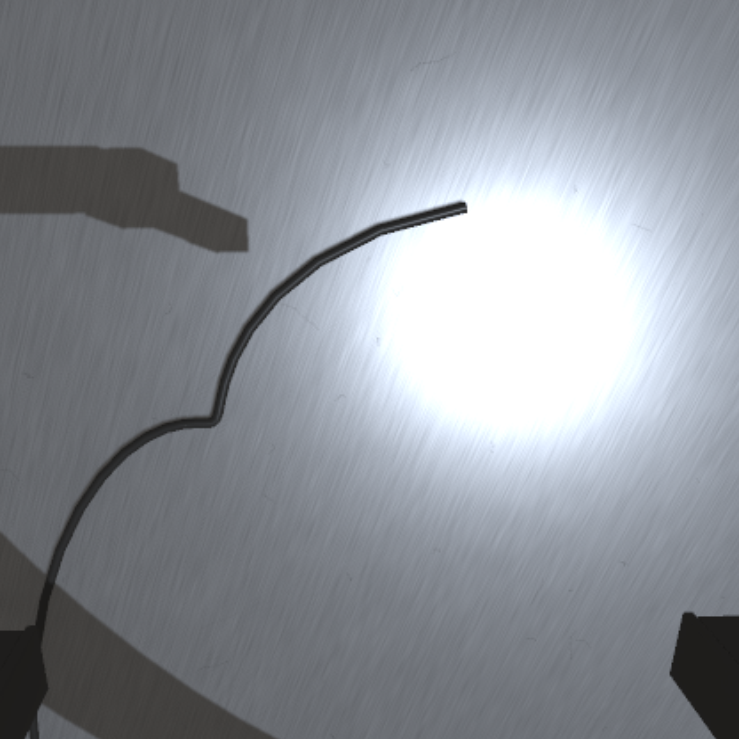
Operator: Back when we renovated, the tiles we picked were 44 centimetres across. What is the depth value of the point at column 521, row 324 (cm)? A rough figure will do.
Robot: 38 centimetres
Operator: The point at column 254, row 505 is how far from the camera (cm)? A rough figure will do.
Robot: 39 centimetres
